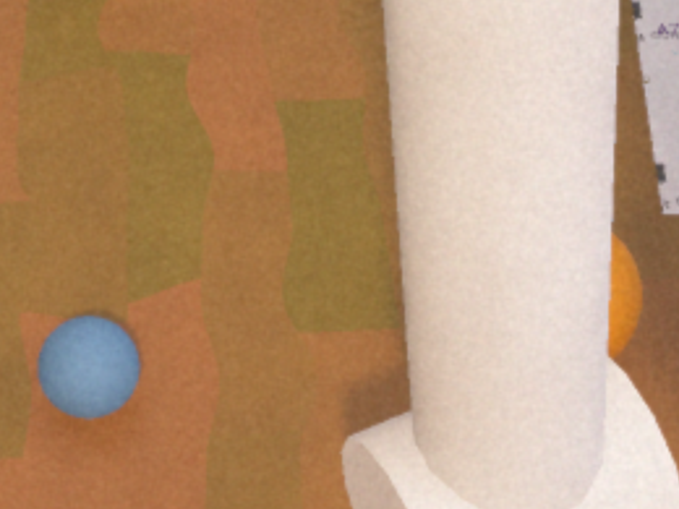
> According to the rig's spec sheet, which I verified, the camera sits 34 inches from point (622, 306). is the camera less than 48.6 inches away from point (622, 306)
Yes
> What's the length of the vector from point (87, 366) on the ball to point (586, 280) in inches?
Around 12.1 inches
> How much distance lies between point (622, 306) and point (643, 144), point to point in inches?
Around 5.2 inches
